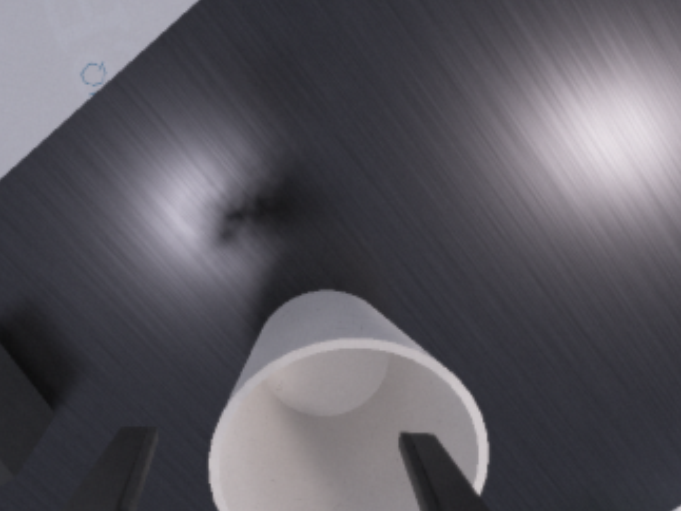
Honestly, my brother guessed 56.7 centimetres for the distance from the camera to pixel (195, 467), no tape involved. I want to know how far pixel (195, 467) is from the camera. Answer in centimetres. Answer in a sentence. The depth is 27.2 centimetres.
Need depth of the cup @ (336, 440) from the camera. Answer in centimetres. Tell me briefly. Roughly 25.4 centimetres from the viewpoint.
